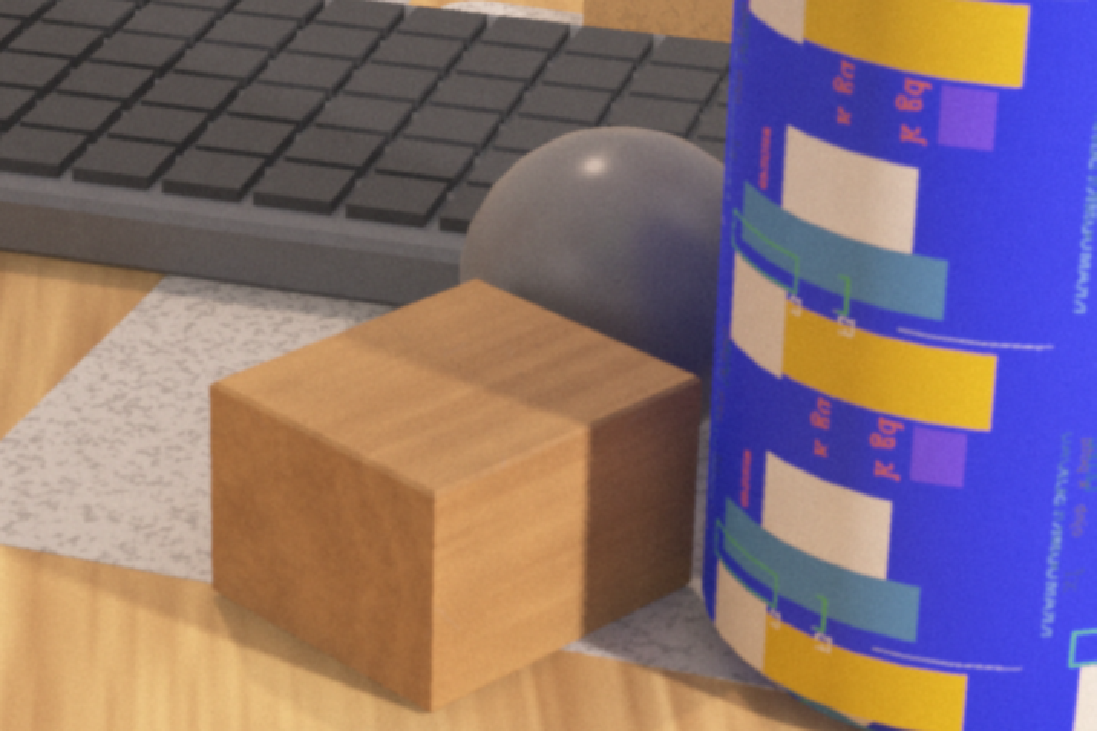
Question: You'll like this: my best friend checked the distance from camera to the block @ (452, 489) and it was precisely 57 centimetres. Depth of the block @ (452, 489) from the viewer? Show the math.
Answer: Distance ≈ 57.0 cm (given)
Answer: 57.0 cm
